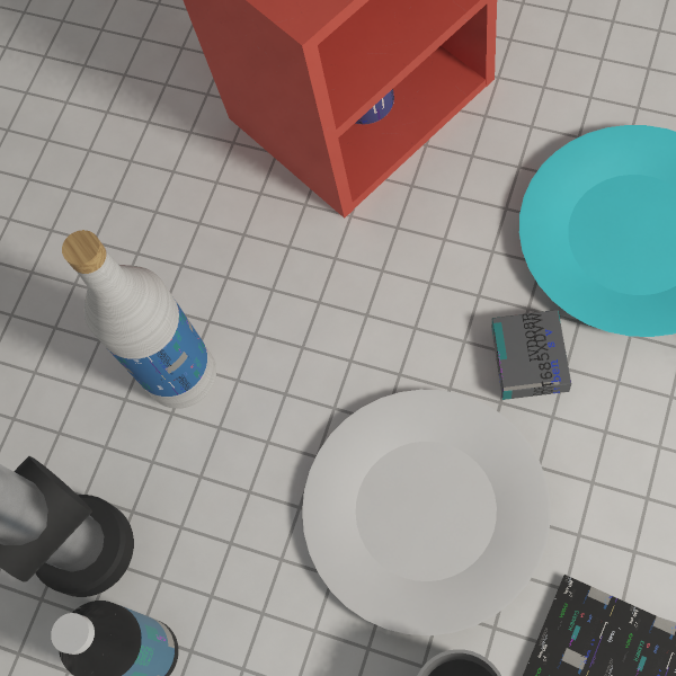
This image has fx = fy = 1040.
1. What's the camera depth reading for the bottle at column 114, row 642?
The camera sees the bottle at column 114, row 642 at a depth of 84.2cm.
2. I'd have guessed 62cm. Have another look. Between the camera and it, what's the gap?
Along the camera's viewing axis, the bottle at column 114, row 642 is 84.2cm out.
